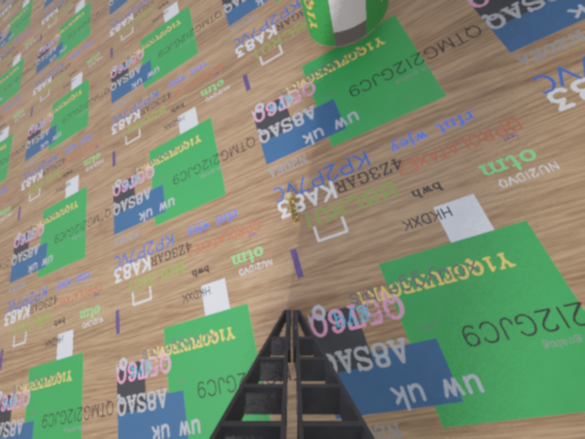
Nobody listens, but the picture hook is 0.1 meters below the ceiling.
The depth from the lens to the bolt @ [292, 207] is 0.17 meters.
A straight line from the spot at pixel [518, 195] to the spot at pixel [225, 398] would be 0.22 meters long.
